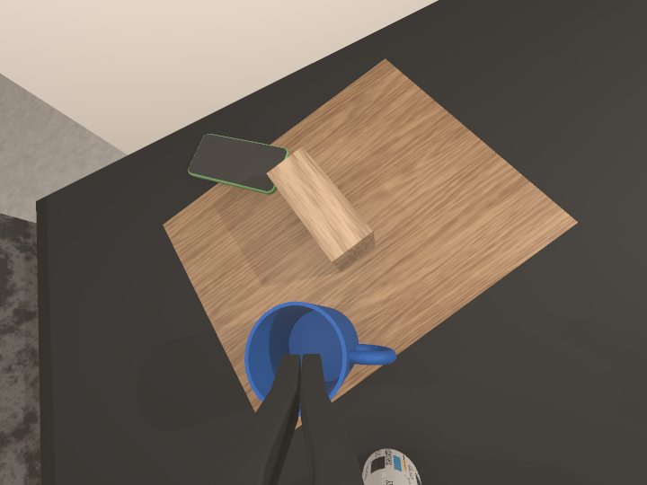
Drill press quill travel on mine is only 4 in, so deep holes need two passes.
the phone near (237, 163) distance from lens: 15 in
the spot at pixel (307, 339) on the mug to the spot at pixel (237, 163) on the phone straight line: 10 in
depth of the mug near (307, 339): 12 in
